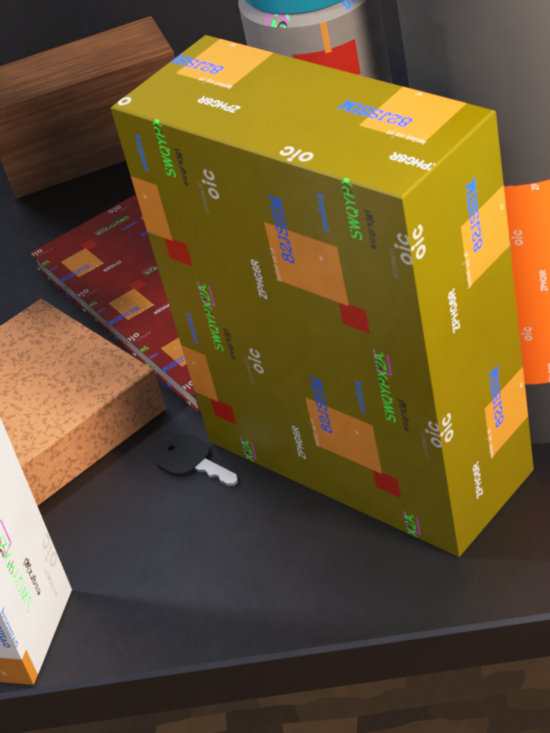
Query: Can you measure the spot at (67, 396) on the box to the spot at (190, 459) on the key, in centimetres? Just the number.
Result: 7.3
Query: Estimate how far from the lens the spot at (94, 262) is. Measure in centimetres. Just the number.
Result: 91.9
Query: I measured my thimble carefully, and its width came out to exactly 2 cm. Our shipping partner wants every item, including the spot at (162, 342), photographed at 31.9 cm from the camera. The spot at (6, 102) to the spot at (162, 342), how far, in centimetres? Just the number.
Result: 21.9
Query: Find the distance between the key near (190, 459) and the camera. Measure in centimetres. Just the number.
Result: 79.3
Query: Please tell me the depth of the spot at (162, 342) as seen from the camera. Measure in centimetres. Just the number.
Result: 85.2
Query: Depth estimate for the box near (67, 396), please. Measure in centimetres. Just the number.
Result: 80.5
